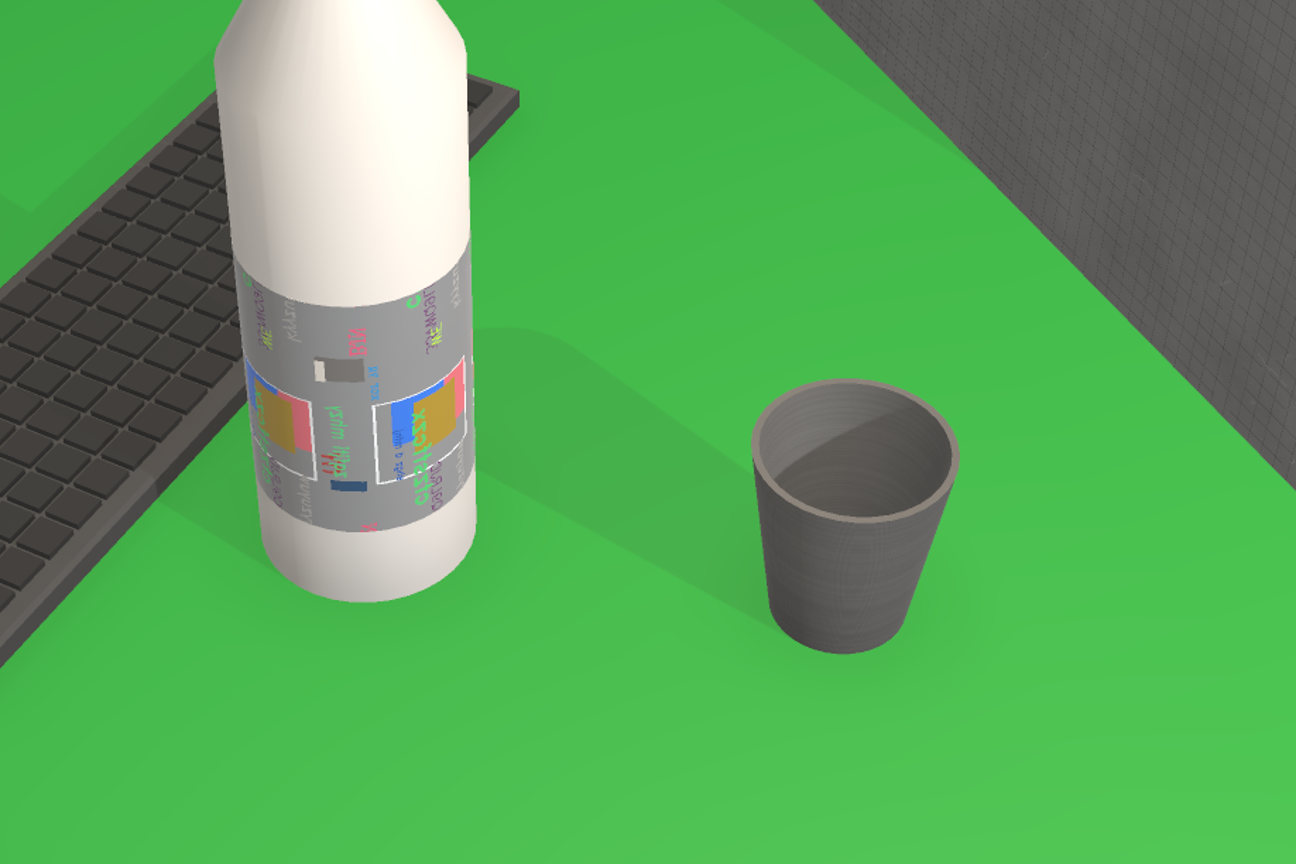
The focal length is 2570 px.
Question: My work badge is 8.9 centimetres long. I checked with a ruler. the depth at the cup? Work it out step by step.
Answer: Physical span ≈ 10.5 cm
Edges: (847, 378), (877, 645)
Span in the image = √((877 − 847)² + (645 − 378)²) = 269 px
Depth = focal length × physical span / span in the image = 2570 × 10.5 / 269 = 100.3 cm
